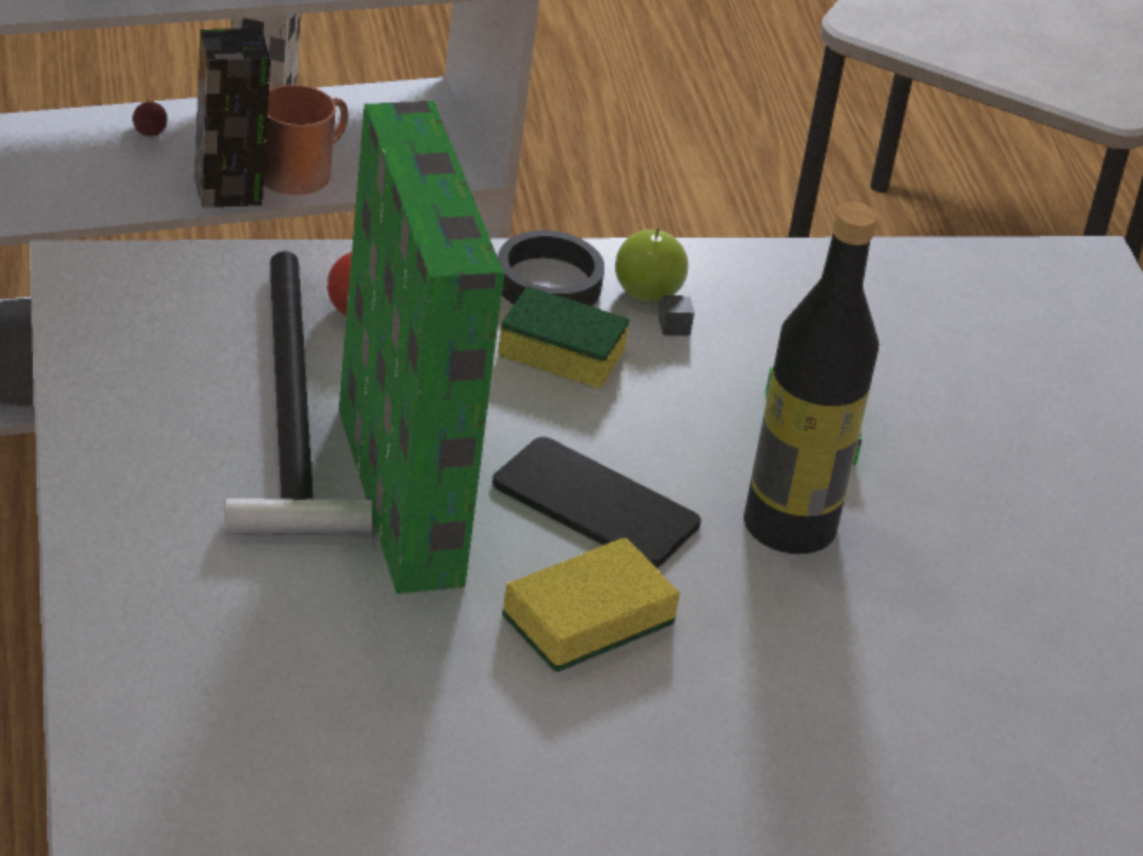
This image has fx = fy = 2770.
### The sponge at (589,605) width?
0.08 m

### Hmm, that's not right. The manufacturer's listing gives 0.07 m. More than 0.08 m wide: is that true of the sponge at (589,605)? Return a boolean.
false

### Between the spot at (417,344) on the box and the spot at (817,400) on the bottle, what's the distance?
0.28 m

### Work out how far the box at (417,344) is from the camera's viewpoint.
1.72 m

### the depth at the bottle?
1.84 m

